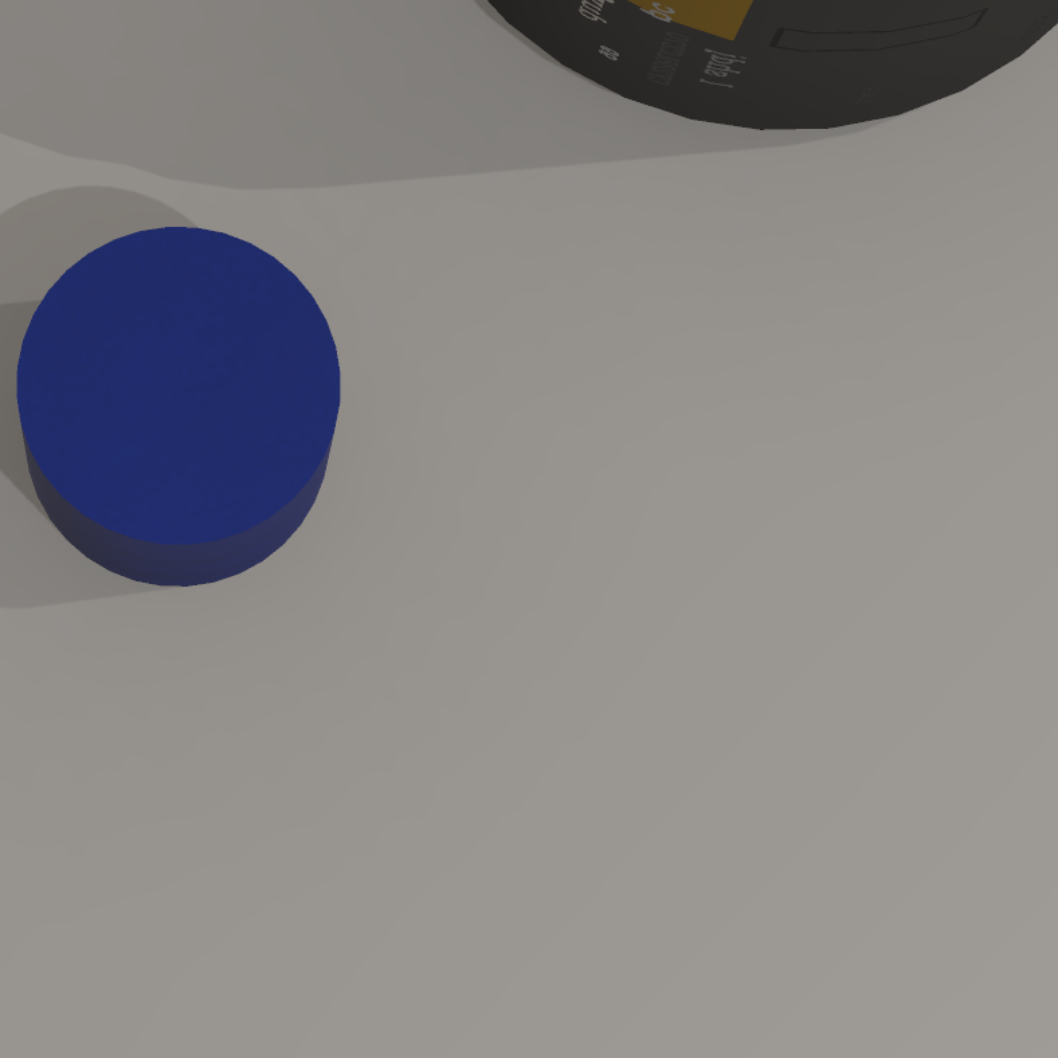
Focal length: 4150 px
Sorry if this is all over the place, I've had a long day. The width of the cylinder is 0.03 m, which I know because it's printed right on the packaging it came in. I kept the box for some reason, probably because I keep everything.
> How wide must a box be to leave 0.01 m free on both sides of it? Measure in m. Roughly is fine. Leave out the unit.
0.05
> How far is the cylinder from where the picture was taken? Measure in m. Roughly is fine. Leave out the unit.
0.39
